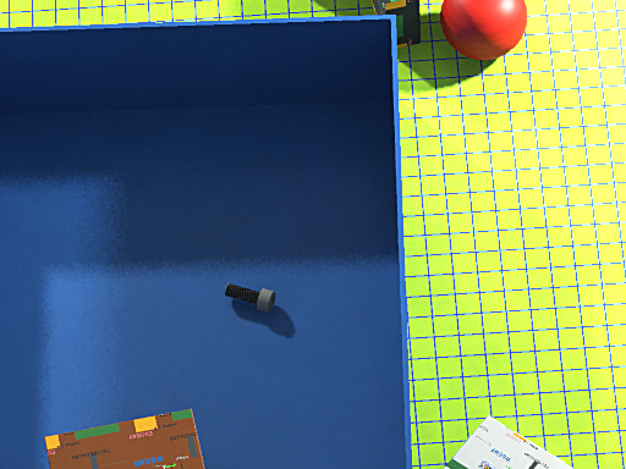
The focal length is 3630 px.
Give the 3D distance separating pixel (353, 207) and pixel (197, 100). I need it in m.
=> The Euclidean distance from pixel (353, 207) to pixel (197, 100) measures 0.18 m.
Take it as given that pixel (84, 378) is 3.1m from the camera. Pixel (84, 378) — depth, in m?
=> The camera is separated from pixel (84, 378) by 3.1 m.
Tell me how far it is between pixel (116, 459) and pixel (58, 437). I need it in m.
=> The segment joining pixel (116, 459) and pixel (58, 437) has a length of 0.05 m.
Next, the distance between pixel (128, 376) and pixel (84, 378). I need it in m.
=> The Euclidean distance from pixel (128, 376) to pixel (84, 378) measures 0.04 m.
